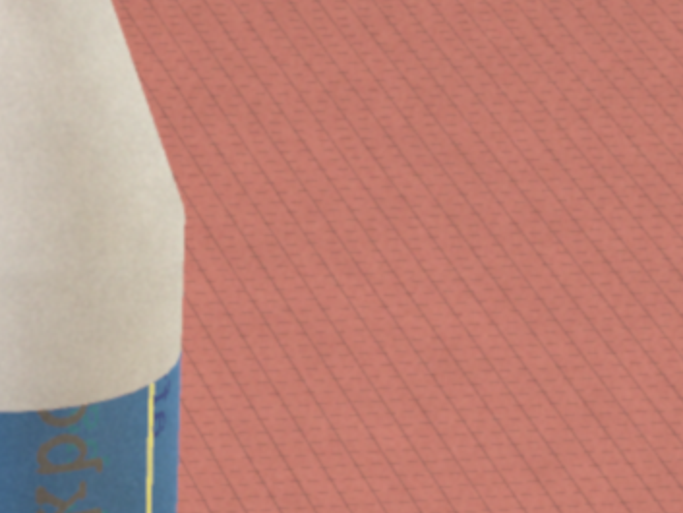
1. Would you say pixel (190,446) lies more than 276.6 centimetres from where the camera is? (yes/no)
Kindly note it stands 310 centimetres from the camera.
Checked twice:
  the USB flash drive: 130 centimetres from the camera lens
Yes.
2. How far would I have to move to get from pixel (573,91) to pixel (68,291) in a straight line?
260.2 centimetres.
